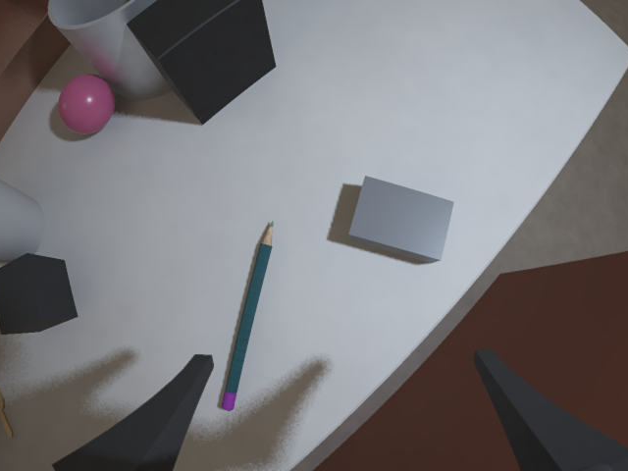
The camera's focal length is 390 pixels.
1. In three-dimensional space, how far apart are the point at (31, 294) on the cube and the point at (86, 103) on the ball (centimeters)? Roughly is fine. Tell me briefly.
approx 12 cm
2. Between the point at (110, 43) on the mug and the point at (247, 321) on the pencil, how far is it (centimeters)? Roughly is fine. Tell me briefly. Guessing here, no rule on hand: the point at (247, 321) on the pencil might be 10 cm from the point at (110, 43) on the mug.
Looks like 18 cm.
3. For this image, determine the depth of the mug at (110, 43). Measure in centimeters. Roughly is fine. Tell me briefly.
18 cm or so.
